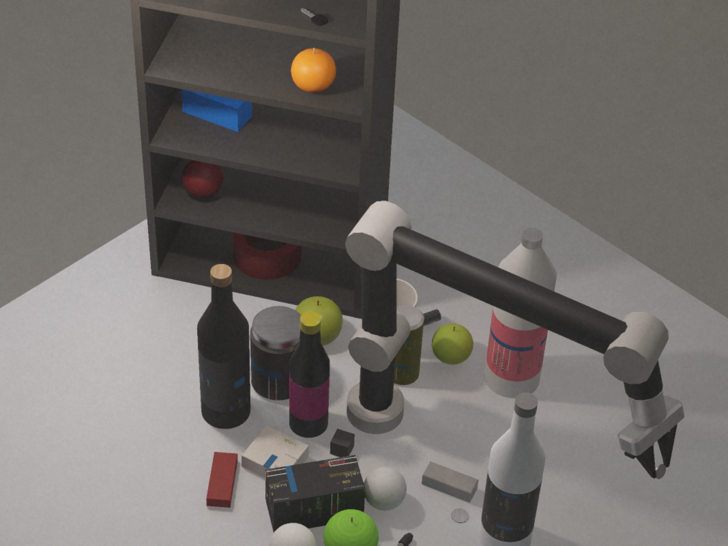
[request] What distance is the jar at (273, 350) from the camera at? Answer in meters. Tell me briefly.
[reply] The distance from the camera to the jar at (273, 350) is 2.51 m.
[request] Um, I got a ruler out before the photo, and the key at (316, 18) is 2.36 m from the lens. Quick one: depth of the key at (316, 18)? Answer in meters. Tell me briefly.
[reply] The z-distance from the camera to the key at (316, 18) is 2.36 m.
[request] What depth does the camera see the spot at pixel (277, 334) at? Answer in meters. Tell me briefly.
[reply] Seen from the camera, the spot at pixel (277, 334) lies at a depth of 2.51 m.
